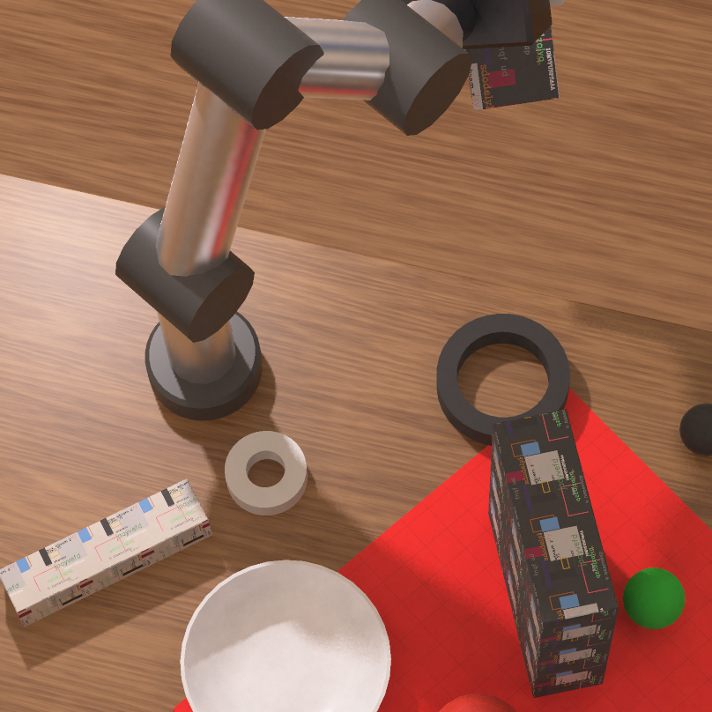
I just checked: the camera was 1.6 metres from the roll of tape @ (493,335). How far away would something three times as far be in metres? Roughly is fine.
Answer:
4.8 metres
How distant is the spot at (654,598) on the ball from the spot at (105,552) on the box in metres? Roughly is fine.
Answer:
0.3 metres
